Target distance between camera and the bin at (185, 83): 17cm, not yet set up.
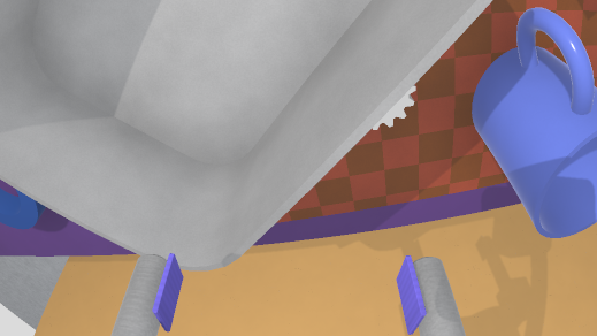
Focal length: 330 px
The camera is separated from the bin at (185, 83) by 16.6cm.
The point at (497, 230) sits 55.5cm from the camera.
